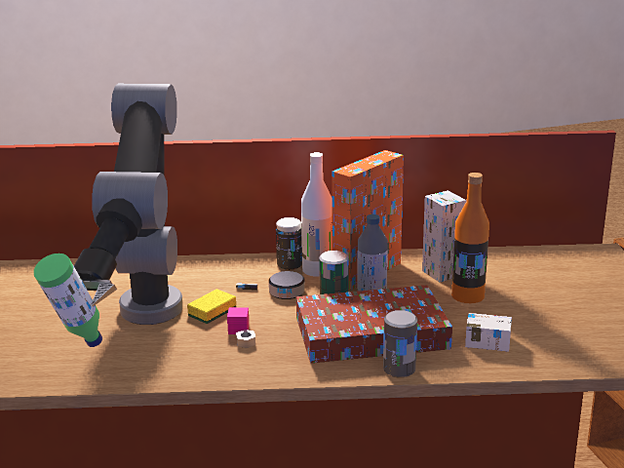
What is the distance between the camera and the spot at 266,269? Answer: 2.32 metres
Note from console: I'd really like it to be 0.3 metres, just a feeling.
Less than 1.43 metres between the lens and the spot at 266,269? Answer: No
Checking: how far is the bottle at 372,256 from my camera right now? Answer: 2.12 metres
